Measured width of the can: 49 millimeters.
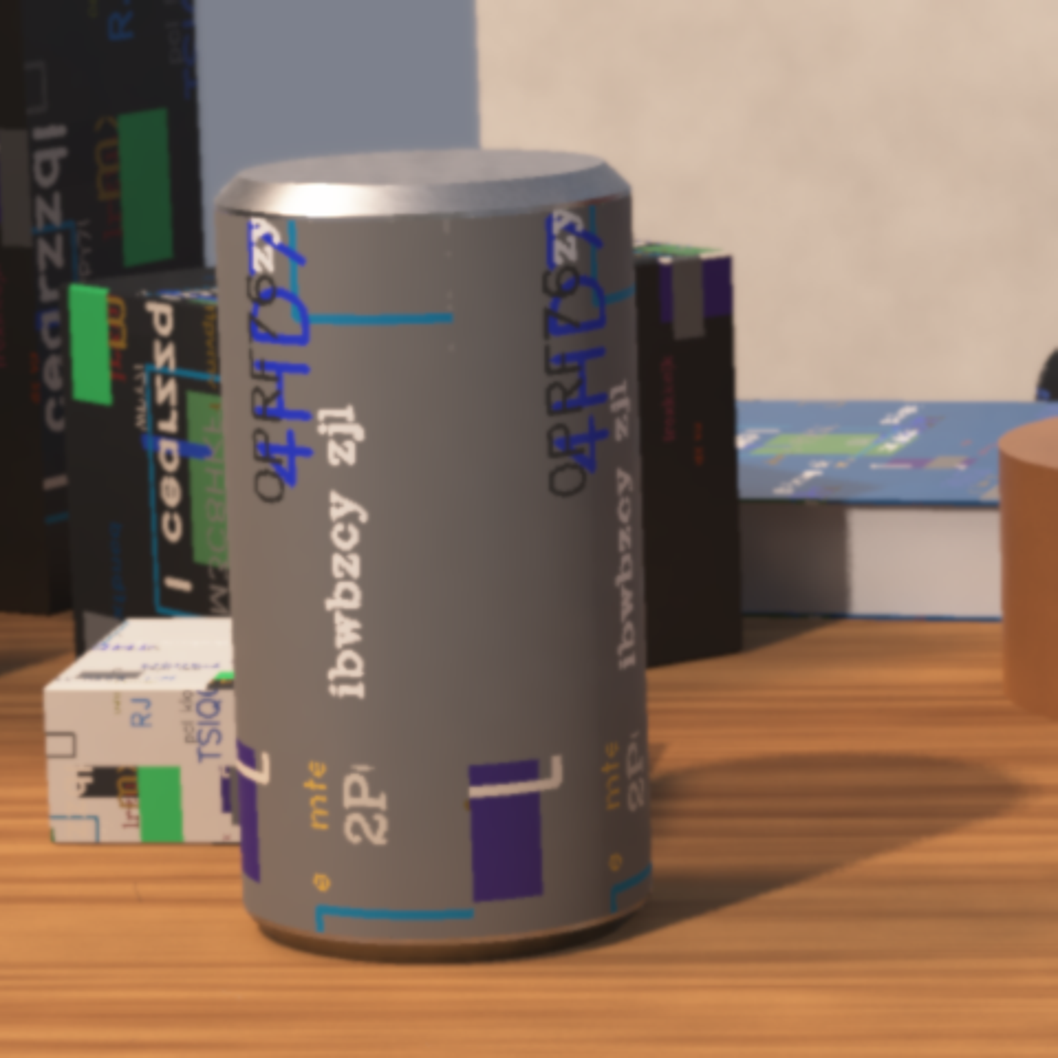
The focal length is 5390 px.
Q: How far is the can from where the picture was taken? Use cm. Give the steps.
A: Actual span = 4.9 cm (from the question)
Edge pixels: (231, 564), (643, 548)
Span in the image = sqrt((643 - 231)^2 + (564 - 548)^2) = 412 px
Distance = focal length * actual span / span in the image = 5390 * 4.9 / 412 = 64.1 cm
